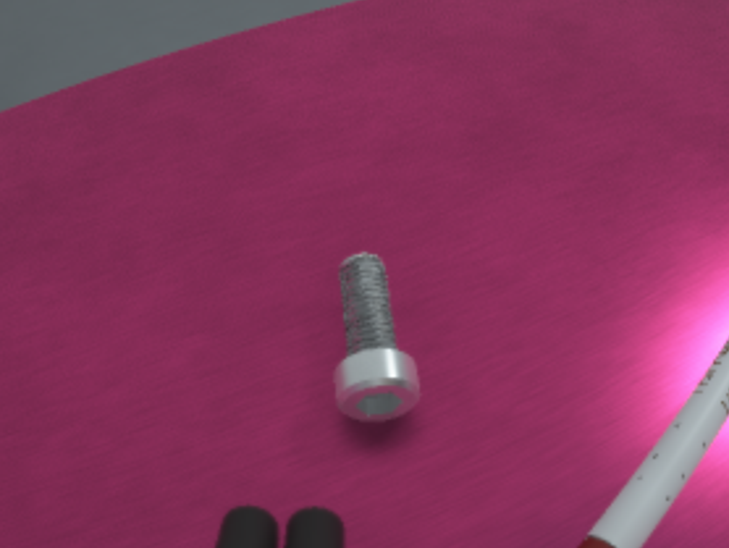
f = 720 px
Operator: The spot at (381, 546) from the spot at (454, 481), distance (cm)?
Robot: 2.9
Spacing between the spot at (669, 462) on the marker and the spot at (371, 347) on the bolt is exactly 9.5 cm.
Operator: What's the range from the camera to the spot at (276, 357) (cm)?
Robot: 23.7
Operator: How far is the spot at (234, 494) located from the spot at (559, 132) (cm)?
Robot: 20.2
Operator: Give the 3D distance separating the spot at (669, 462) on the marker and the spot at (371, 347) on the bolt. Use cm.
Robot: 9.5
